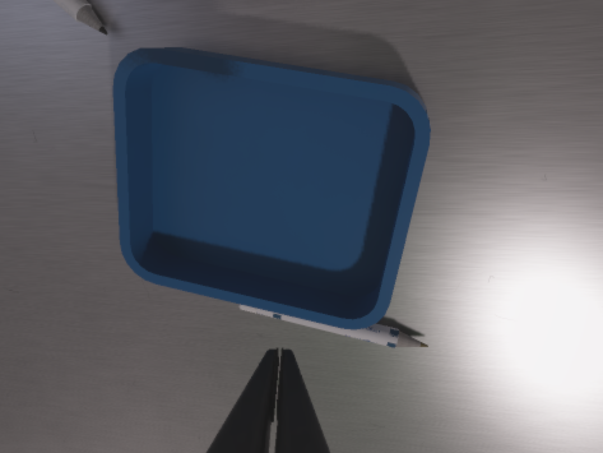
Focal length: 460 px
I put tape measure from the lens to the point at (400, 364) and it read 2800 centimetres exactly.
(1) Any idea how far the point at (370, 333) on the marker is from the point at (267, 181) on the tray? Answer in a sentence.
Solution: I get 10.7 centimetres.
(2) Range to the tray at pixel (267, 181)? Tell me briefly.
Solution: Depth: 26.2 centimetres.
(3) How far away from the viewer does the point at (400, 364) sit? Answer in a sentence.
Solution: About 28.8 centimetres, going by the photo. Is 2800 centimetres a typo?
